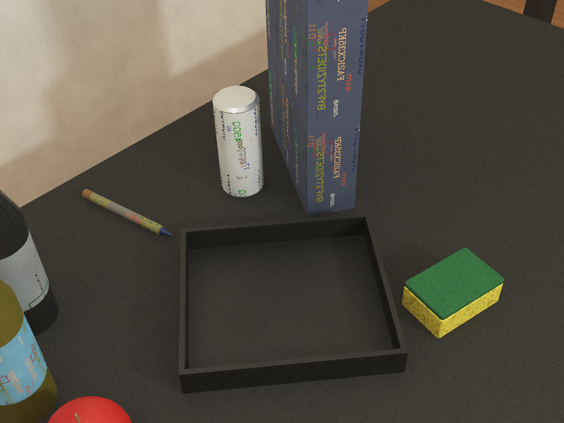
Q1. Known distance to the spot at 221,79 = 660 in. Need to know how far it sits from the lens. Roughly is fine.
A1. Roughly 52 in. The 660 in figure must have the wrong number or unit.

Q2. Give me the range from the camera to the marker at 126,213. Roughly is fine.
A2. 32 in

